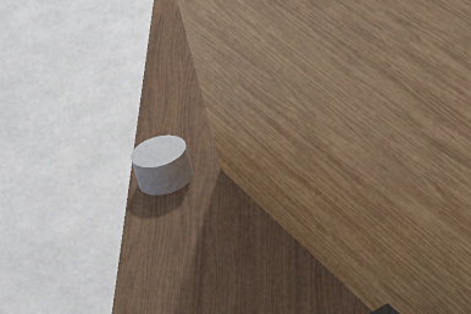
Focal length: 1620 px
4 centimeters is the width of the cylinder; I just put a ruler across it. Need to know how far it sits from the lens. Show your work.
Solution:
True size ~ 4.0 cm (your figure)
Opposite edges: (136, 172), (188, 157)
Size in pixels = sqrt((188 - 136)**2 + (172 - 157)**2) = 54 px
Depth = focal length * true size / size in pixels = 1620 * 4.0 / 54 = 120.0 cm
